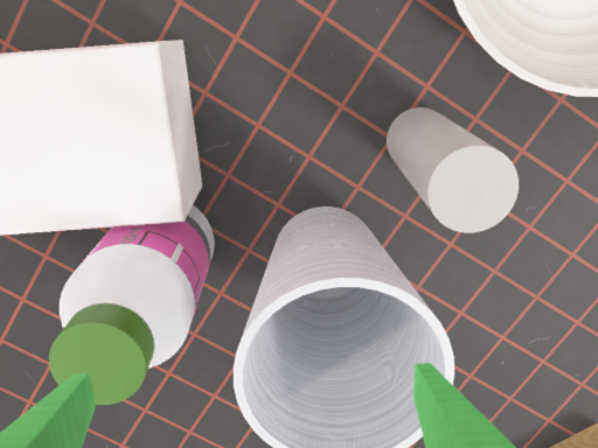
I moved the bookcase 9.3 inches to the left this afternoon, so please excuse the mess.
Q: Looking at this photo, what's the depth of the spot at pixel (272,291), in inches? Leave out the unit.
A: 7.5
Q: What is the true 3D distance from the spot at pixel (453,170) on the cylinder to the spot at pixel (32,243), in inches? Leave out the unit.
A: 8
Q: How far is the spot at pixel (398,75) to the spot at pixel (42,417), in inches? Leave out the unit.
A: 7.9
